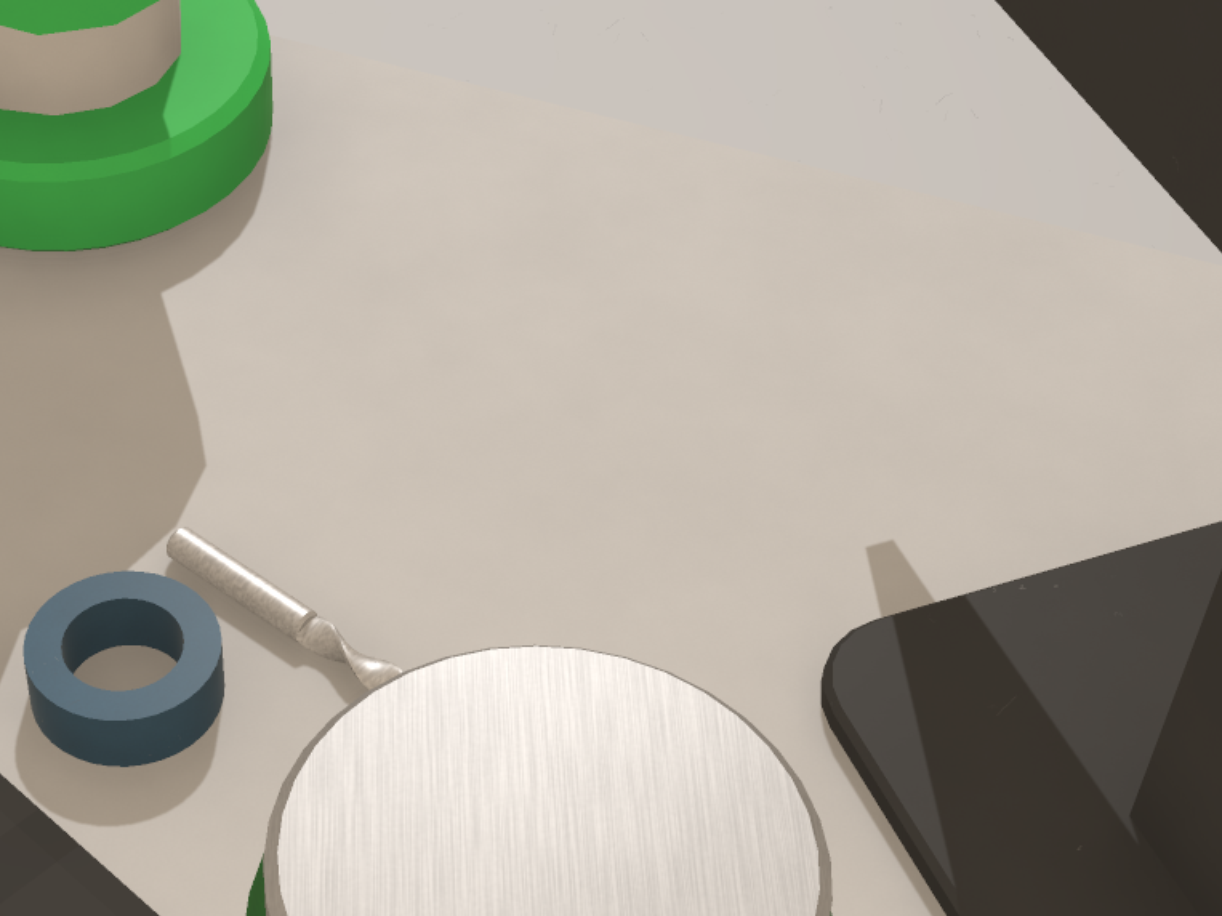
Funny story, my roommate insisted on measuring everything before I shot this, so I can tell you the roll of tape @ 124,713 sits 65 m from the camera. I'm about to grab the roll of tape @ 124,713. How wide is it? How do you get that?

65 m can't be right, so I'll go by the picture.
Depth ≈ 64.8 cm
Endpoints: (28, 679), (222, 658)
Apparent size = √((222 - 28)² + (679 - 658)²) = 195 px
Focal length ≈ 2500 px
True size = depth · apparent size / focal length = 64.8 · 195 / 2500 = 5.1 cm
